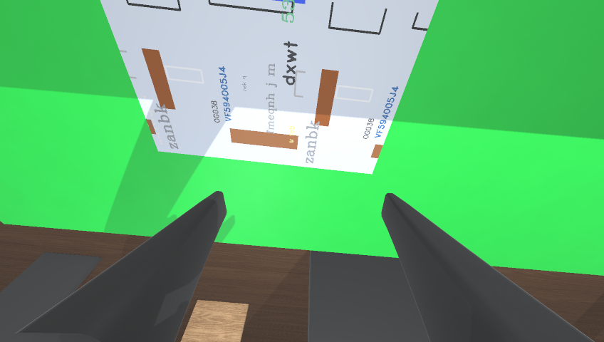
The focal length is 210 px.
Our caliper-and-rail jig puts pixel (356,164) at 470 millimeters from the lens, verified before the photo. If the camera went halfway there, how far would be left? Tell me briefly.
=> Going by the figure you gave, it's 235 millimeters.
